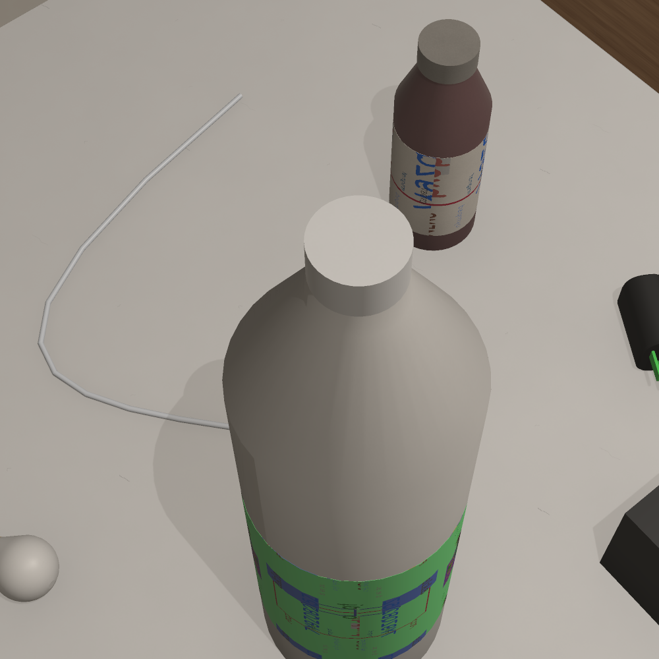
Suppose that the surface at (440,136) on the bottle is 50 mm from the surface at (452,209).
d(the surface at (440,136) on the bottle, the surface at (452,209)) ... 50 mm
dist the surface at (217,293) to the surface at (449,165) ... 117 mm
